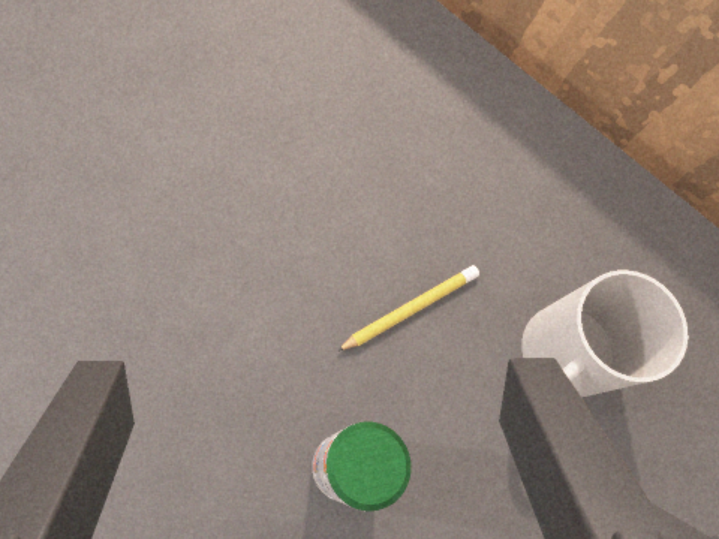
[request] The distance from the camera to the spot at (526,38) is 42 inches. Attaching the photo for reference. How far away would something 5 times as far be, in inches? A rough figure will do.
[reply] Going by the figure you gave, it's 210 inches.
